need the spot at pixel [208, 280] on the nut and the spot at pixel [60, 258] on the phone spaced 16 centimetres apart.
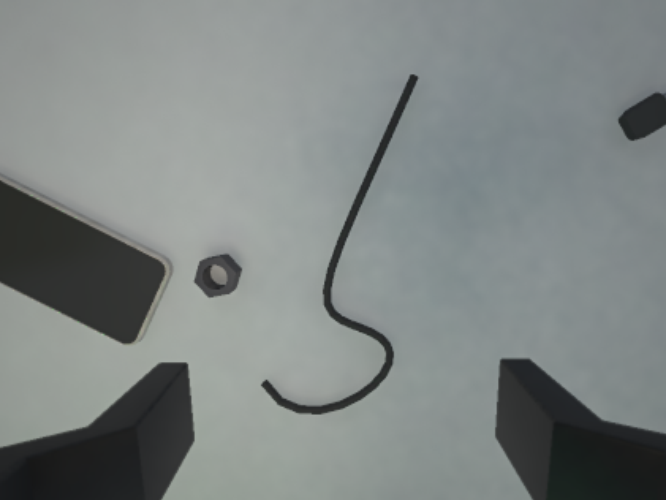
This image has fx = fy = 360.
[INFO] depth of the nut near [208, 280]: 25.2 centimetres
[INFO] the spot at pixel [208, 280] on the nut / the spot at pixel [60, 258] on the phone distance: 10.4 centimetres
